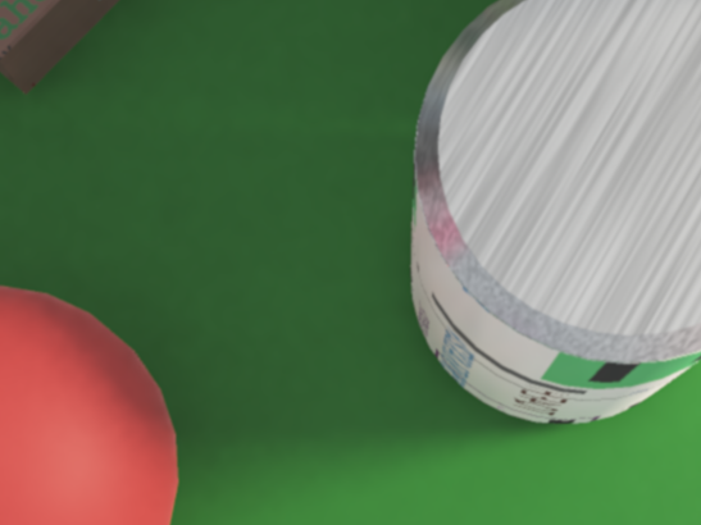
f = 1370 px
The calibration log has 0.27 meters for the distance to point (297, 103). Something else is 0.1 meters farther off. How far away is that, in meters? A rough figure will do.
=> 0.37 meters
